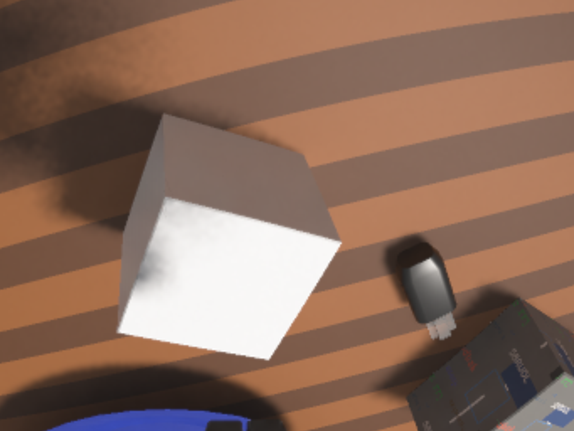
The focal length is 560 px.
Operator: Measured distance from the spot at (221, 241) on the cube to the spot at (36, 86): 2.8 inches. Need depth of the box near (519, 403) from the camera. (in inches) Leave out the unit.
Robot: 8.4
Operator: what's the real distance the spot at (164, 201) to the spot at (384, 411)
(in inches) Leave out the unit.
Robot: 7.7
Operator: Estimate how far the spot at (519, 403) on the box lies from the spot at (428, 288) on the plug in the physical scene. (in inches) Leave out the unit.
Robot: 2.7
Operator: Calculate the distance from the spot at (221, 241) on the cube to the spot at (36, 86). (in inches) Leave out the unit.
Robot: 2.8
